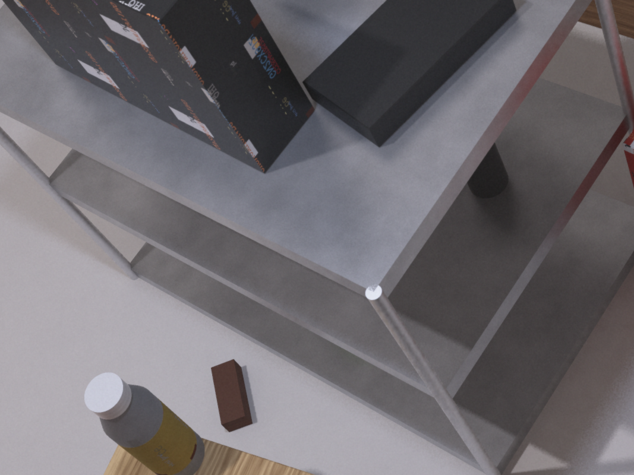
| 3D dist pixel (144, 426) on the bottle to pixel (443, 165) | 11.6 inches |
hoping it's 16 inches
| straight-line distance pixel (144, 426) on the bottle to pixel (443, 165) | 11.6 inches |
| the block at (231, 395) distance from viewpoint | 44 inches |
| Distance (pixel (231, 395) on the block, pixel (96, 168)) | 9 inches |
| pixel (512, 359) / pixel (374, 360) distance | 7 inches |
